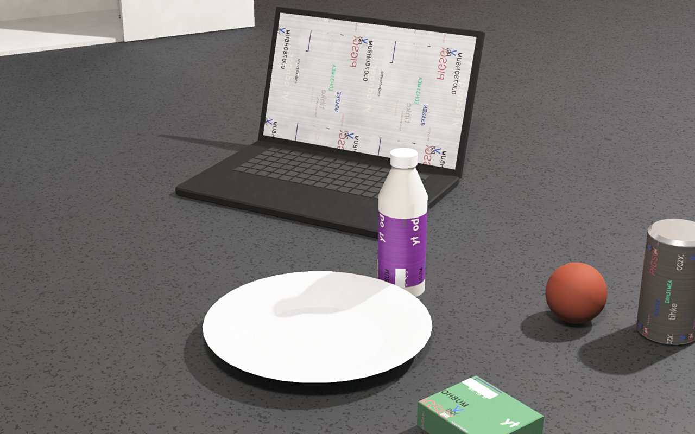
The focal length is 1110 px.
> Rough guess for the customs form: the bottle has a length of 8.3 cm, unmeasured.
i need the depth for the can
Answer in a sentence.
Its depth is about 114.7 cm.
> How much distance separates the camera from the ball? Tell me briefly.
Looks like 118.3 cm.
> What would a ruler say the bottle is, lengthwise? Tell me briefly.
16 cm end to end.
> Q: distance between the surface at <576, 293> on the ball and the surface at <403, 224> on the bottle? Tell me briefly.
Estimated: 20.3 cm.
